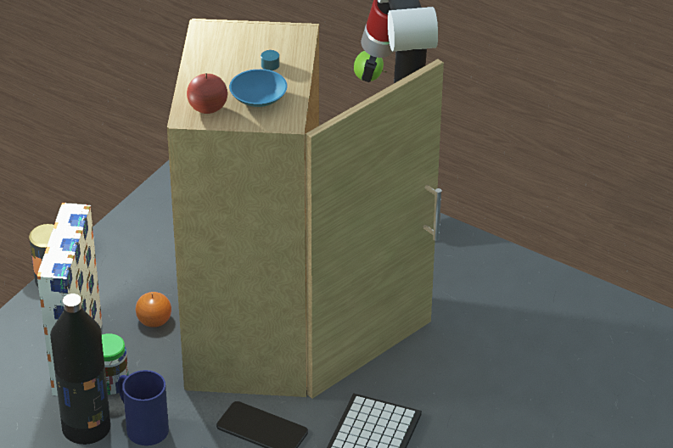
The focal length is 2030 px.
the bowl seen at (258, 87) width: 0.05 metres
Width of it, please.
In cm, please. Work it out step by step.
Real size ≈ 5.0 cm (from the question)
There's nothing to calculate: the width is 5.0 cm.
